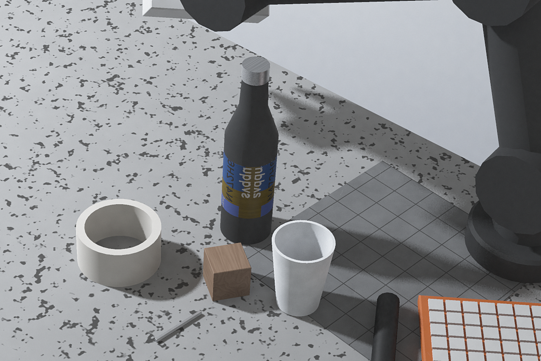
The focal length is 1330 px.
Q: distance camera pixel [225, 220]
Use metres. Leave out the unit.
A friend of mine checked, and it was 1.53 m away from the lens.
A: 1.53
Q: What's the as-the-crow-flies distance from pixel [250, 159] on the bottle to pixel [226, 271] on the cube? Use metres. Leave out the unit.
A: 0.12
